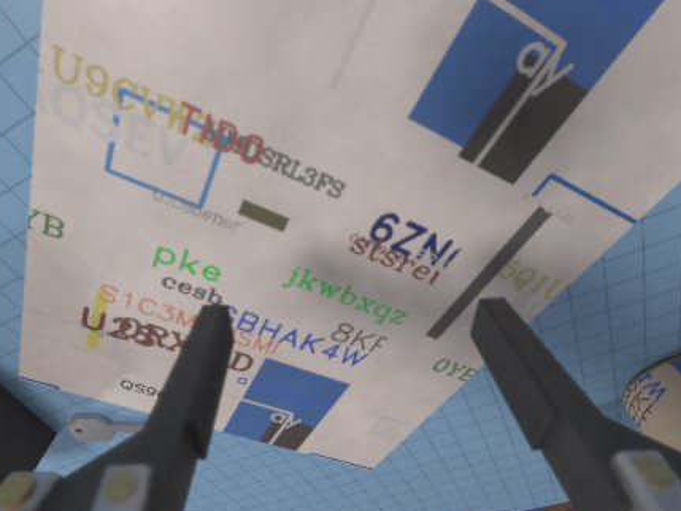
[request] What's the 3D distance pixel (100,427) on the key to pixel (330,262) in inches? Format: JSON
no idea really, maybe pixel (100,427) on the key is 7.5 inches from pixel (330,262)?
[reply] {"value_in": 6.6}
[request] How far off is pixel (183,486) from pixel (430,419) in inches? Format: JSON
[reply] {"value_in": 7}
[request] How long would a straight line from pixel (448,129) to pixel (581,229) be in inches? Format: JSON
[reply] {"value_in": 2.8}
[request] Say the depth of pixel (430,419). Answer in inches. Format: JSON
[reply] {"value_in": 8.3}
